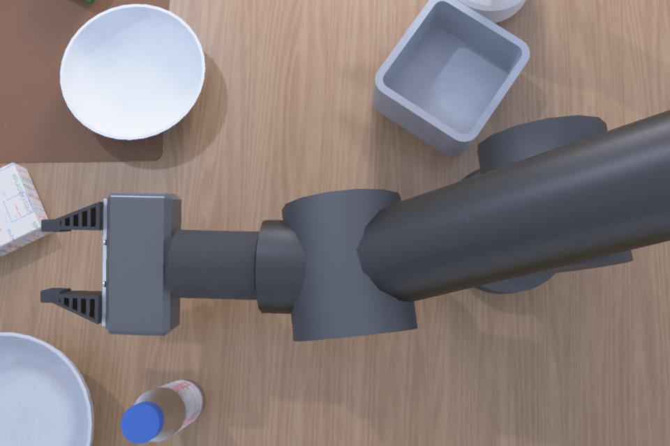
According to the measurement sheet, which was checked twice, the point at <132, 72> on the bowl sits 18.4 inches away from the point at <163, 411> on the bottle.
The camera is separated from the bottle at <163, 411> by 22.7 inches.
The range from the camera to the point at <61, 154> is 30.4 inches.
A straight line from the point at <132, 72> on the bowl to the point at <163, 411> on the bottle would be 18.4 inches long.
